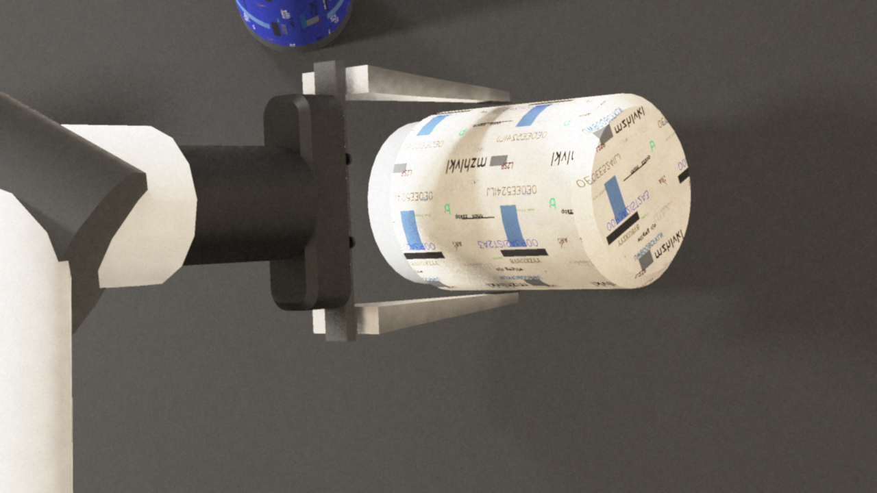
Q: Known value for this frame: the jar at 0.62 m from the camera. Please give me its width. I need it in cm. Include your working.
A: Depth ~ 62.0 cm (from the question)
Edges: (528, 104), (530, 289)
Size in the image = sqrt((530 - 528)**2 + (289 - 104)**2) = 185 px
Focal length ~ 1760 px
Actual size = depth * size in the image / focal length = 62.0 * 185 / 1760 = 6.5 cm
